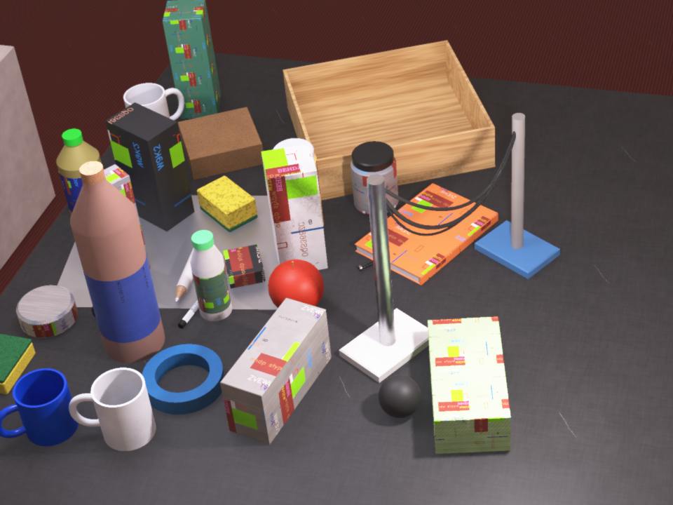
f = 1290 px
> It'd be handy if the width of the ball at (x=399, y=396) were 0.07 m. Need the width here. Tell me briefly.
Measured across, the ball at (x=399, y=396) comes to 0.06 m.
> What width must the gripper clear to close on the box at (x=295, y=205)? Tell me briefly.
Edge to edge, the box at (x=295, y=205) spans 0.07 m.
